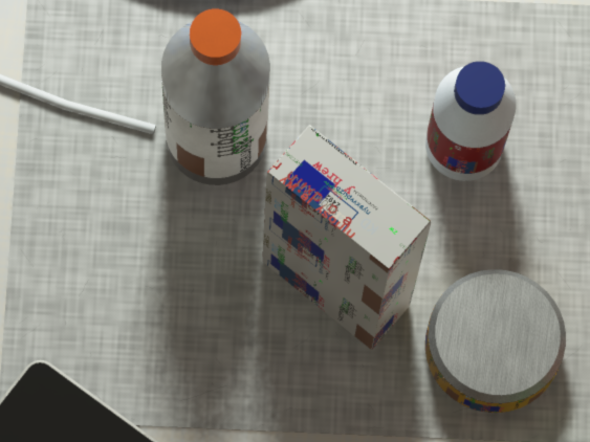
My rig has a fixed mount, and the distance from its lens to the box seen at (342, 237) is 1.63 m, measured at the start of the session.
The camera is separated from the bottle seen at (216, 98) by 1.69 m.
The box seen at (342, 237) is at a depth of 1.63 m.
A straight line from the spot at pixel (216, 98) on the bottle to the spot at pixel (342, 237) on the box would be 0.14 m long.
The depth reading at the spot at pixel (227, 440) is 1.79 m.
